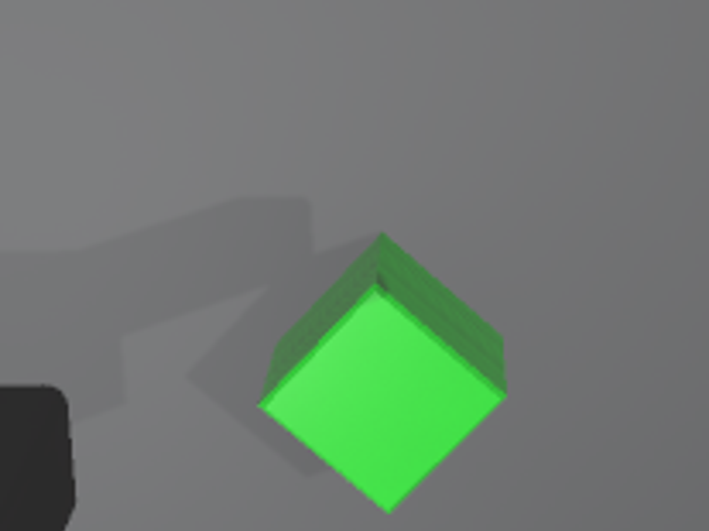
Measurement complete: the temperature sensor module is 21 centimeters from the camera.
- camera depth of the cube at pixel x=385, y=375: 24 centimeters.
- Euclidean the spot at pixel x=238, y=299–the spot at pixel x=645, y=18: 8 centimeters.
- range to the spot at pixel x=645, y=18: 25 centimeters.
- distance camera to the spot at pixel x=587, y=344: 27 centimeters.
